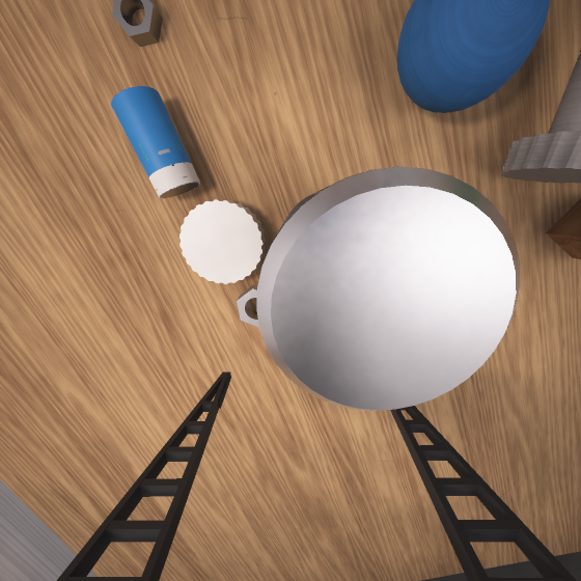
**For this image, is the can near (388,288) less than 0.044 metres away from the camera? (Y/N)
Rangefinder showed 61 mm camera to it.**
N

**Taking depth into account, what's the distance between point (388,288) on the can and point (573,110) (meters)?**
0.161

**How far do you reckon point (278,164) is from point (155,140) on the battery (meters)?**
0.07

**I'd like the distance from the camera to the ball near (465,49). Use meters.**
0.103

